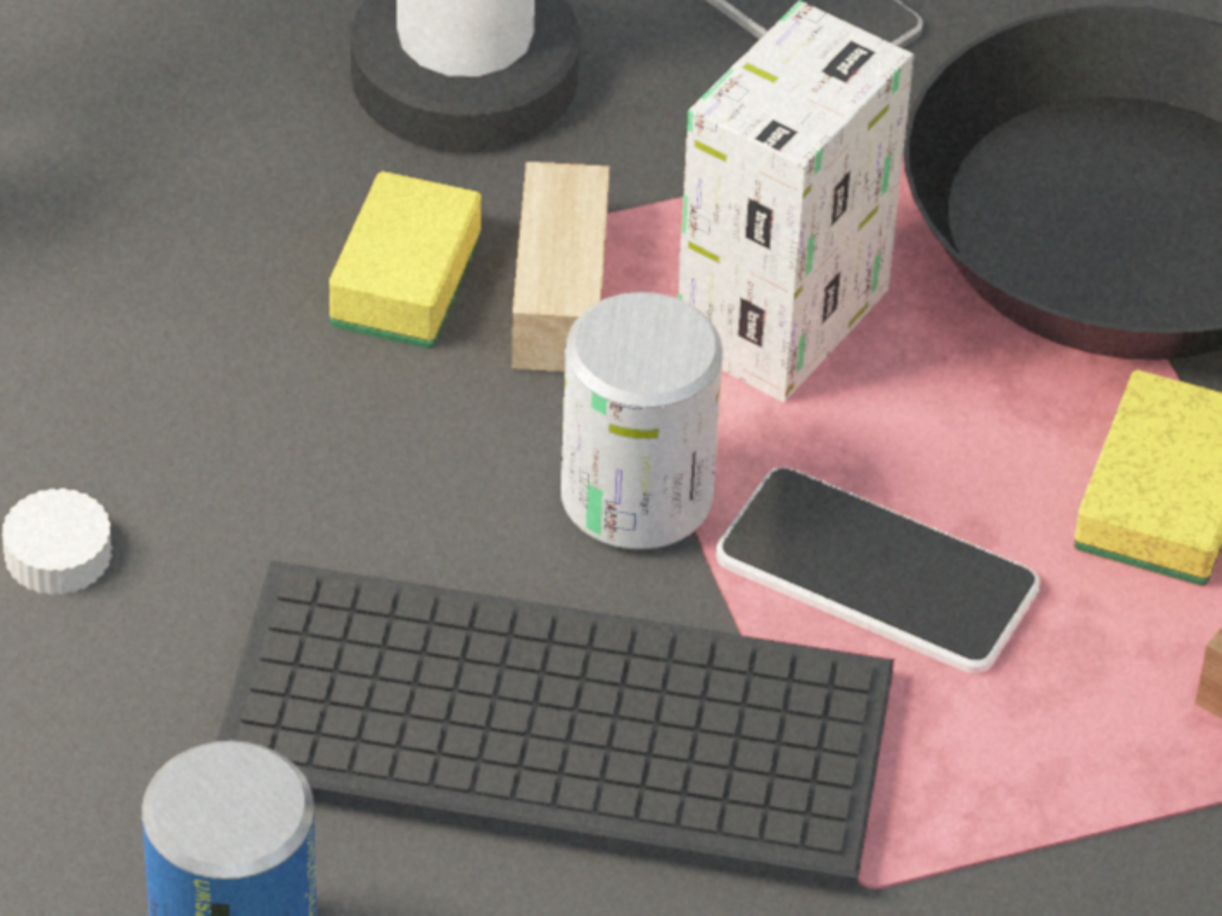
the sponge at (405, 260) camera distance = 2.27 metres
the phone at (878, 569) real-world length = 0.14 metres
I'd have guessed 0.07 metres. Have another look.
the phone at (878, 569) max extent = 0.14 metres
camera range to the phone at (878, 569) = 2.15 metres
